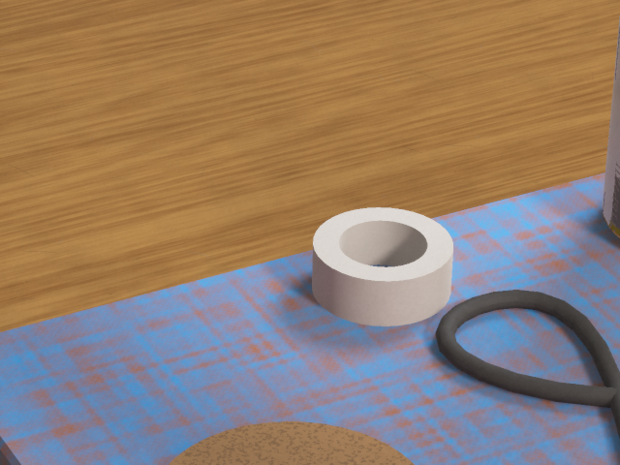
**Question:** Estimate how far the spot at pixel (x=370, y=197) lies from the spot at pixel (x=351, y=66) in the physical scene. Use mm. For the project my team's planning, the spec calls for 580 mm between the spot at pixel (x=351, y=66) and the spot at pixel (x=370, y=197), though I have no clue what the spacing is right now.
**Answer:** 235 mm

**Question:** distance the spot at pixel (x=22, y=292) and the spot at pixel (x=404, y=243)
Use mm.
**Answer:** 1151 mm

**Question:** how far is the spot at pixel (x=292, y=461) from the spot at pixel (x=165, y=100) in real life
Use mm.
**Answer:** 1517 mm

